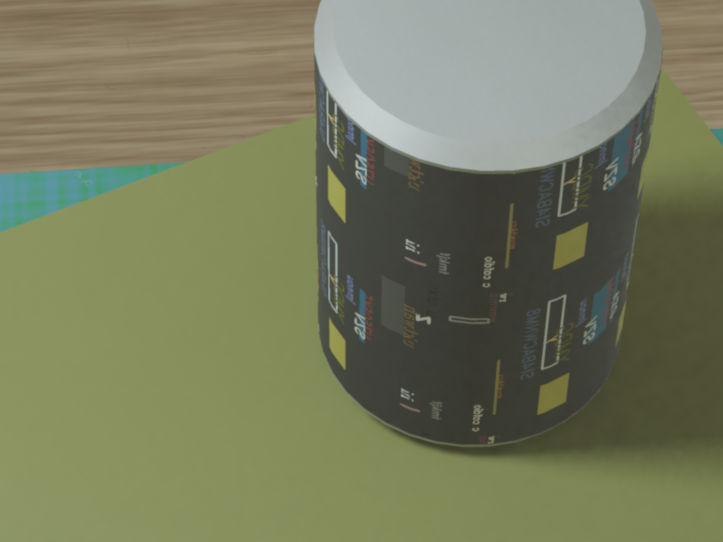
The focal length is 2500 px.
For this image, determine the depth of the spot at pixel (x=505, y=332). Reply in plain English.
It's roughly 552 mm from the lens.
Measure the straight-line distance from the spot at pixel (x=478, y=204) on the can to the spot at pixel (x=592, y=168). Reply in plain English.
approx 25 mm
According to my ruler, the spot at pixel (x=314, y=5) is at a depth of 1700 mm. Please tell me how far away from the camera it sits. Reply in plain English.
That's 1700 mm.
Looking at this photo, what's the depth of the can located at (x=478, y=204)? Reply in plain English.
The camera is 518 mm from the can located at (x=478, y=204).
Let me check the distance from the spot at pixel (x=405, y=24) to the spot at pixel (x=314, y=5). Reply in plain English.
Straight line: 1179 mm.
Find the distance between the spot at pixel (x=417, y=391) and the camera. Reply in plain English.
It's 577 mm away.
